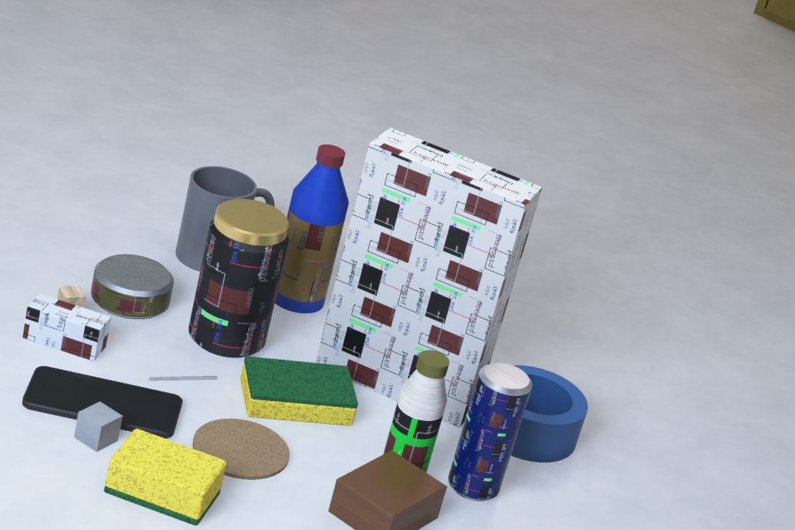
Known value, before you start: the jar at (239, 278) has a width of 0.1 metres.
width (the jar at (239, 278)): 0.1 metres
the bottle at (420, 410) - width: 0.05 metres
